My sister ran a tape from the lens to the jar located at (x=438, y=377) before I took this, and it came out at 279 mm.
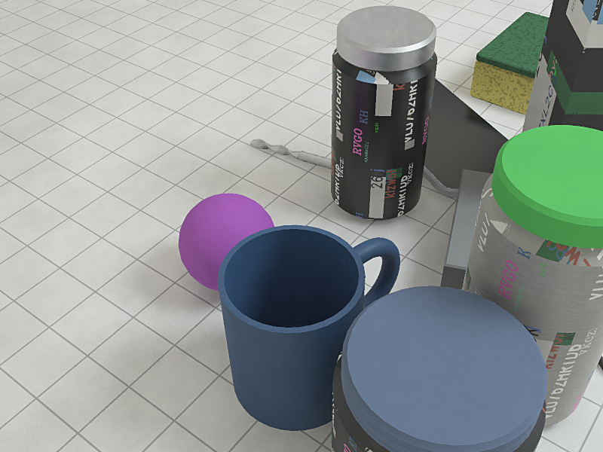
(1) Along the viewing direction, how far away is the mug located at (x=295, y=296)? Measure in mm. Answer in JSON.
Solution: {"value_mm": 412}
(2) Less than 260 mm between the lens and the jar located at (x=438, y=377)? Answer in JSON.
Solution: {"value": false}
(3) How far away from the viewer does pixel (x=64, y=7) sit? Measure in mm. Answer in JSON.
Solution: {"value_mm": 796}
